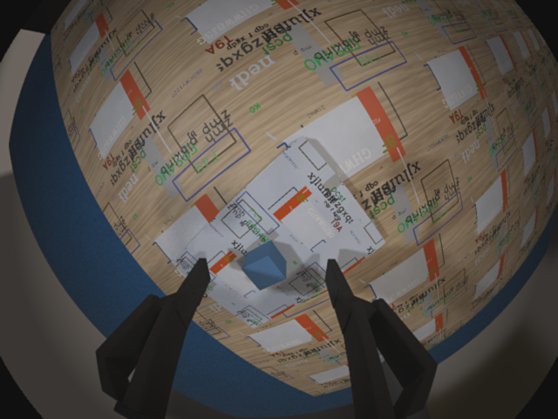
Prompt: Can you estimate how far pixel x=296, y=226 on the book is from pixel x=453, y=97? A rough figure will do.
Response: 23 centimetres

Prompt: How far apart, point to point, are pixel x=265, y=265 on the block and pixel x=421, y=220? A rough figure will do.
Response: 17 centimetres

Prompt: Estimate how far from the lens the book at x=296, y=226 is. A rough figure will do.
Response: 16 centimetres

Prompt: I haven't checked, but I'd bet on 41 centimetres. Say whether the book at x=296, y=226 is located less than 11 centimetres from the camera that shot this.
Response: no

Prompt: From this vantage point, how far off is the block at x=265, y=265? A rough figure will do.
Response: 14 centimetres

